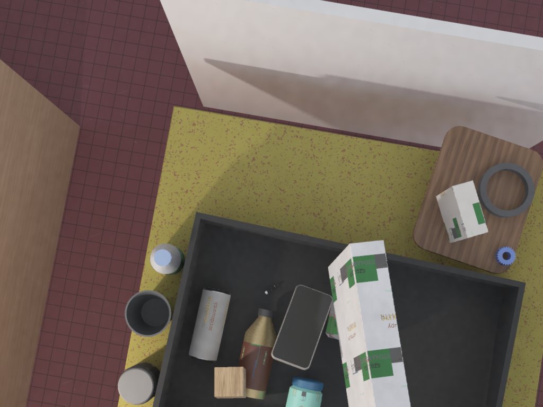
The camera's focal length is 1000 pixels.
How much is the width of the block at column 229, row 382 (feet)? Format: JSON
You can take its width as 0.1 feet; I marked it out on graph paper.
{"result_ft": 0.1}
